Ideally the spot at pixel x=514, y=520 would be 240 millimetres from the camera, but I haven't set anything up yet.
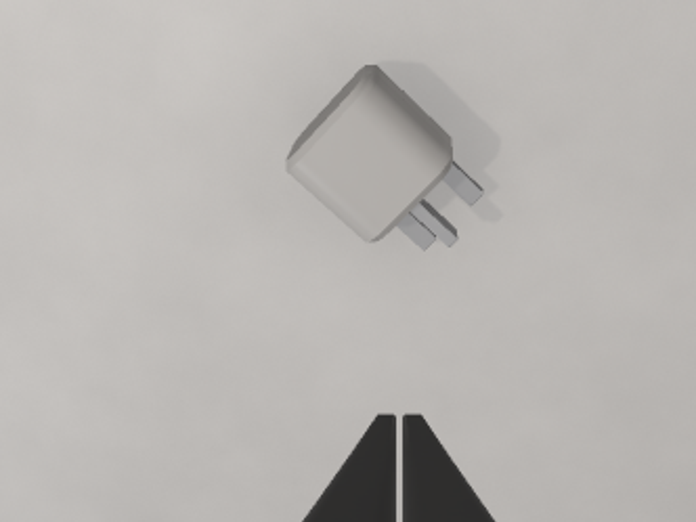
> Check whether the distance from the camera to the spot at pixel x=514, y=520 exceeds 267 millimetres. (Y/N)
Y
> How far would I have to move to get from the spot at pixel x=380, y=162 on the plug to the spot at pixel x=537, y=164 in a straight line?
62 millimetres
